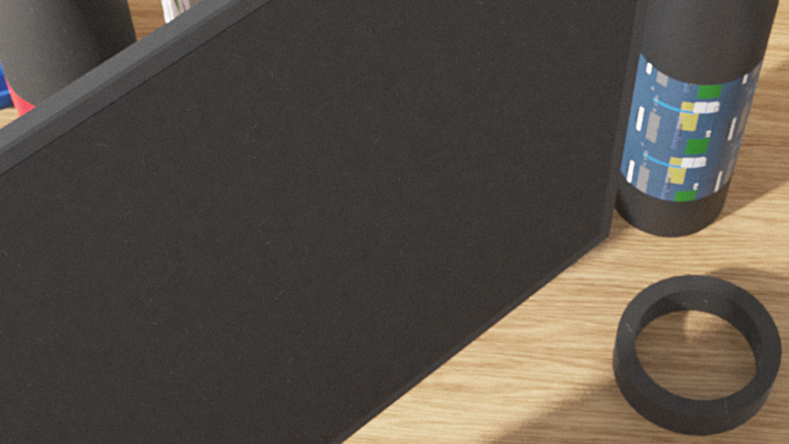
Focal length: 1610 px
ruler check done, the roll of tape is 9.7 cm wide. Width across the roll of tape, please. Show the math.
Actual span: about 9.7 cm (as stated)
There's nothing to calculate: the width is 9.7 cm.
